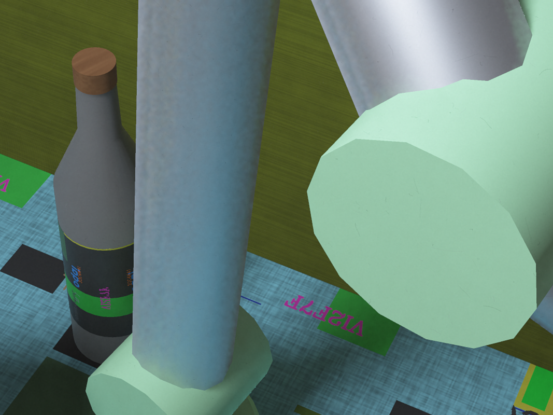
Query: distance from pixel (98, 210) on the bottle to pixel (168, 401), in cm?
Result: 15.1 cm
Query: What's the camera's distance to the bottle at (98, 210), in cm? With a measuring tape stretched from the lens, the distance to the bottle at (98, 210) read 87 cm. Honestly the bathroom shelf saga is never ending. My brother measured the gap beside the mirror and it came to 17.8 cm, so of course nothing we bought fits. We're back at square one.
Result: 87 cm
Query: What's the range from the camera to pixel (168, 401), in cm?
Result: 81.7 cm
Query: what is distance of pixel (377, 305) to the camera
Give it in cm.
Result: 46.6 cm
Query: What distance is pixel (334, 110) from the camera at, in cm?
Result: 132.5 cm
